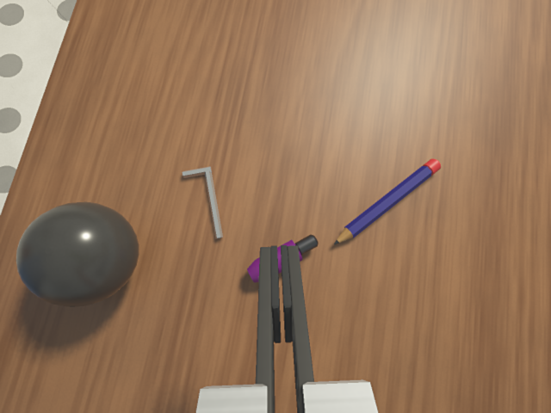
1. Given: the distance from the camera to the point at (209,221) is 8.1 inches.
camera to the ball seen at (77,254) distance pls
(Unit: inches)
around 5.8 inches
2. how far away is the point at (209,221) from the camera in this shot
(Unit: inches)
8.1 inches
